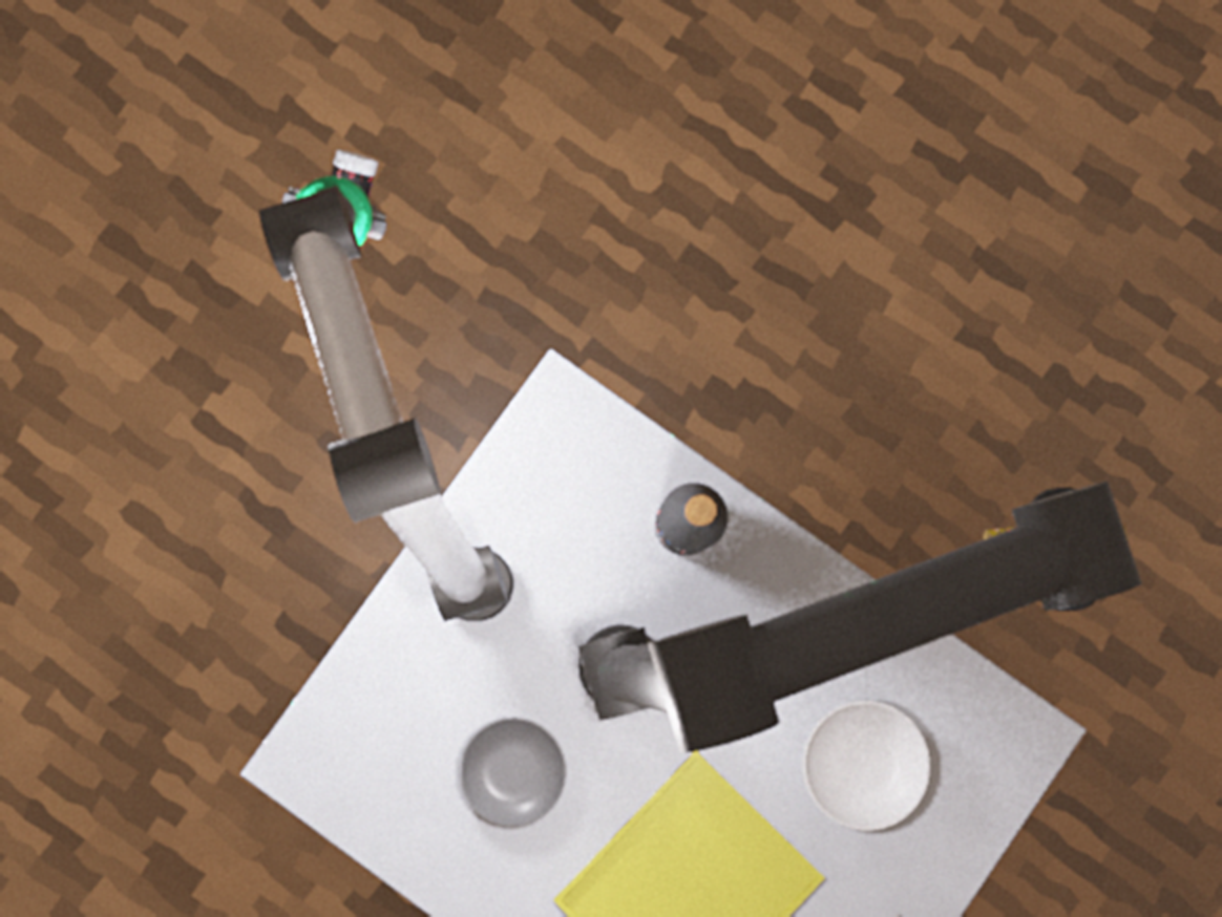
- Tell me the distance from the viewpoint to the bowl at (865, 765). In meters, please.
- About 1.71 metres
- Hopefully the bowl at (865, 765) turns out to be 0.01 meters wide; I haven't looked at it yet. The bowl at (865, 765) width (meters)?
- About 0.15 metres
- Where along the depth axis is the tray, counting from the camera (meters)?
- About 1.7 metres
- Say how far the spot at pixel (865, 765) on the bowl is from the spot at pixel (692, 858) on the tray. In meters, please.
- About 0.24 metres
